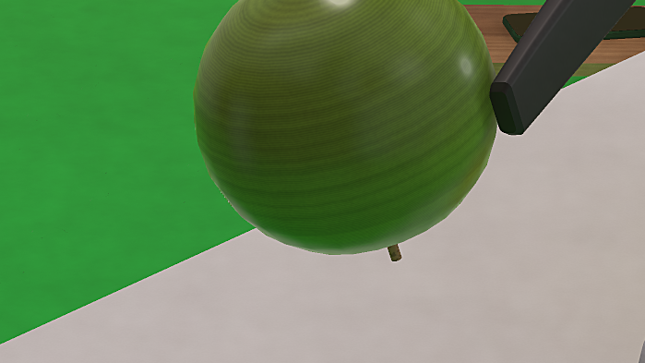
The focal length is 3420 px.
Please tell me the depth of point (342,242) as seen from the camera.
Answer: 751 mm
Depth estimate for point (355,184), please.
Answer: 737 mm
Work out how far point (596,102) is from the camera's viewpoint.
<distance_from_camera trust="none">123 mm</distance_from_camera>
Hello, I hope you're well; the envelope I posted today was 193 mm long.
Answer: 1685 mm
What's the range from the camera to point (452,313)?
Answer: 1448 mm
